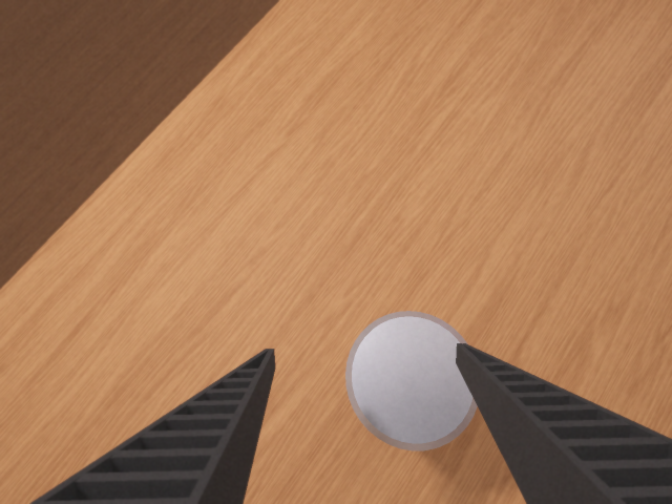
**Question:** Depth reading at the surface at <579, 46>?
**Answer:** 0.387m.

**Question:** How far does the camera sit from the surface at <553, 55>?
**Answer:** 0.388m.

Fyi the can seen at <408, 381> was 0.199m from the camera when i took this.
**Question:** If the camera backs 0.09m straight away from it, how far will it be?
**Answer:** 0.289m.

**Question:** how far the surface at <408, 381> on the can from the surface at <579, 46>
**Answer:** 0.407m.

